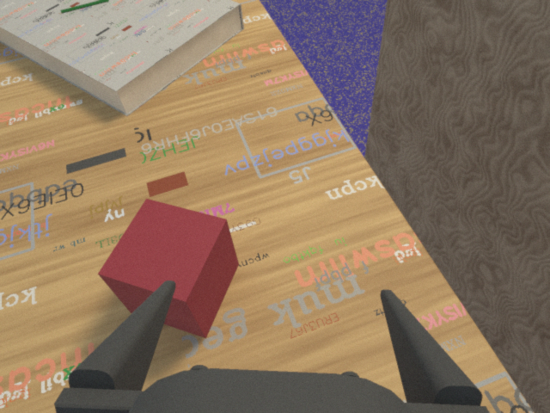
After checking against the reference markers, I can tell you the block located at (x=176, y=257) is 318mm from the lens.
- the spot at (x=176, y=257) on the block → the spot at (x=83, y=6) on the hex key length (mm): 475
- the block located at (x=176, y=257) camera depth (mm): 318
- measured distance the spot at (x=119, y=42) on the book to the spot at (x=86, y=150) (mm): 157
